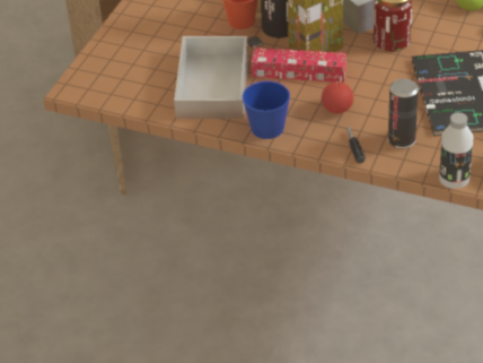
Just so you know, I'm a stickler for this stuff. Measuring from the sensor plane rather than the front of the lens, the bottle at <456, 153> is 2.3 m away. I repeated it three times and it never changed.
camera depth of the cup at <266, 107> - 2.5 m
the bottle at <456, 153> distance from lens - 2.3 m
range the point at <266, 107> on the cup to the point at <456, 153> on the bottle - 0.4 m
